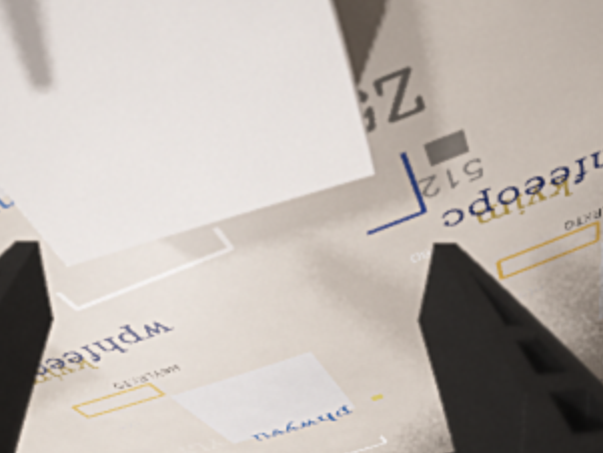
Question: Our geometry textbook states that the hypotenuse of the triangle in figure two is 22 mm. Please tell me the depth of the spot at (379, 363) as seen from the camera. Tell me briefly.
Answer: Along the camera's viewing axis, the spot at (379, 363) is 251 mm out.

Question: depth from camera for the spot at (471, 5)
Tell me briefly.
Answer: The spot at (471, 5) is at a depth of 138 mm.

